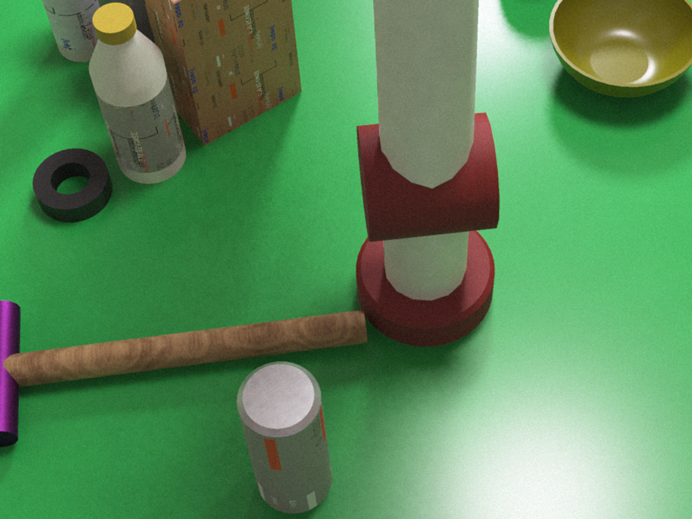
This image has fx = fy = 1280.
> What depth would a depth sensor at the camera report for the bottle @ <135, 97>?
0.973 meters.
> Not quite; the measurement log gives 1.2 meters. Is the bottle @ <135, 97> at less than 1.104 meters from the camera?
No.
